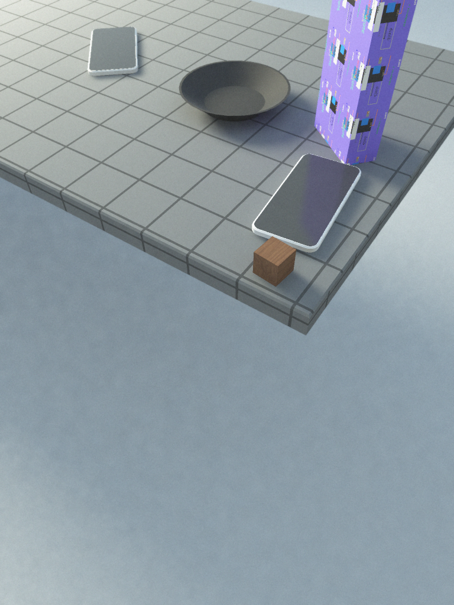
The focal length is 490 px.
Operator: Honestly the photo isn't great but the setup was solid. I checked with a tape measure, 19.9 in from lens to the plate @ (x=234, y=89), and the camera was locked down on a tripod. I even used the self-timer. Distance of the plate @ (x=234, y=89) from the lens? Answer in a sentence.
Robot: The depth is 19.9 in.
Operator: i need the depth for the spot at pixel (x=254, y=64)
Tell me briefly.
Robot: 20 in from the camera.
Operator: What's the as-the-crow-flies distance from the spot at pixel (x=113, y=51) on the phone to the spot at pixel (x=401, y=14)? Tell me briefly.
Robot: Straight line: 13.4 in.
